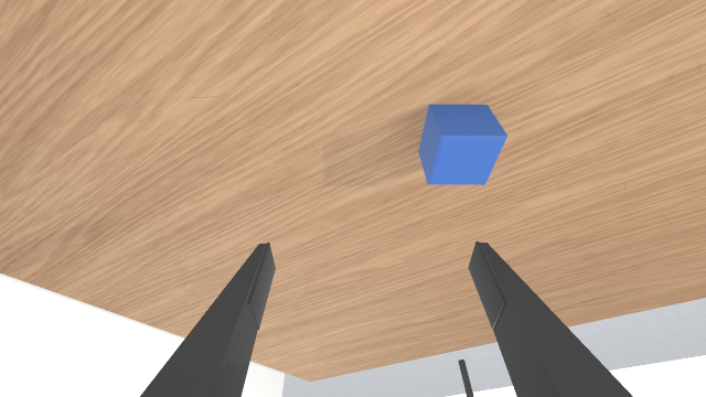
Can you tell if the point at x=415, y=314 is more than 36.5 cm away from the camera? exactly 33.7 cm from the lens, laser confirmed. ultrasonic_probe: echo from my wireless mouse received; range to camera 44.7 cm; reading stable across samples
no
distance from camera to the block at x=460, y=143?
That's 13.8 cm.
